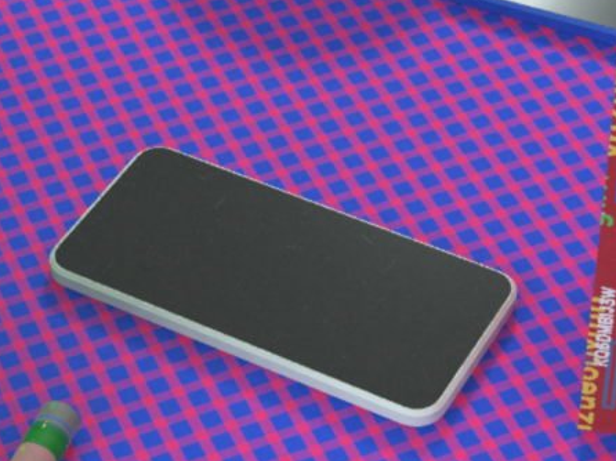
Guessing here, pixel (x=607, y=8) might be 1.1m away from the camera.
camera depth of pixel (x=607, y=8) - 0.925m
